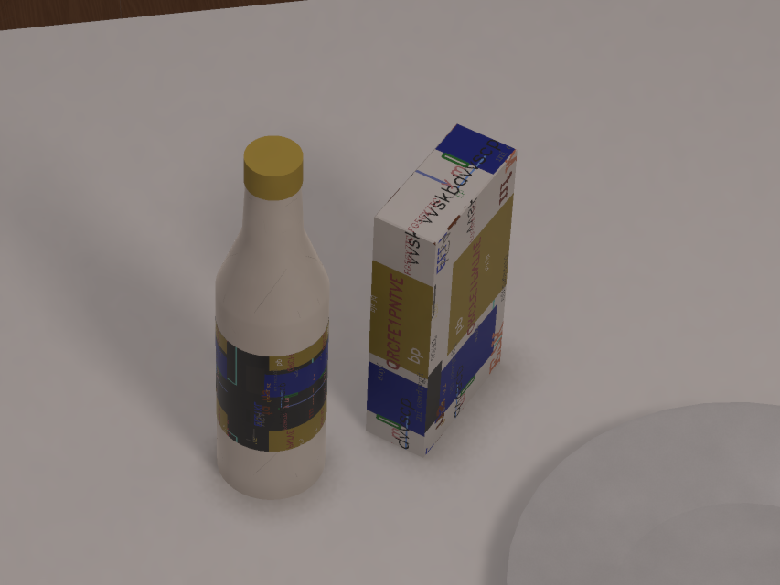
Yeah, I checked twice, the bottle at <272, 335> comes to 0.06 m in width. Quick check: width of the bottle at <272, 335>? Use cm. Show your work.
Physical size = 6.0 cm (as stated)
So the width is 6.0 cm.
